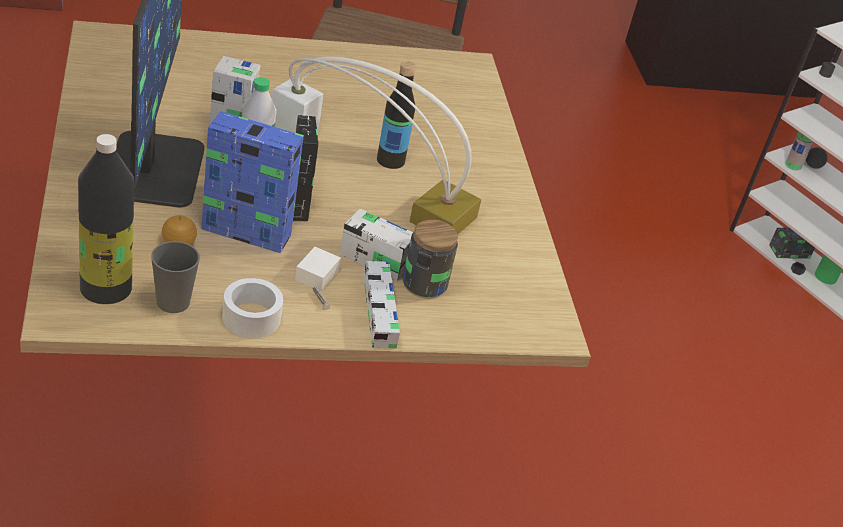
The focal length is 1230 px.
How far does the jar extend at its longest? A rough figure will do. About 14 centimeters
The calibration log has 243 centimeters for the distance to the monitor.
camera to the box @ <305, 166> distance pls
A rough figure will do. About 227 centimeters
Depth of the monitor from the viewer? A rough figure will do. 243 centimeters
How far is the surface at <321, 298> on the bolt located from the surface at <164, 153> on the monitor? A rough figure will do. About 50 centimeters
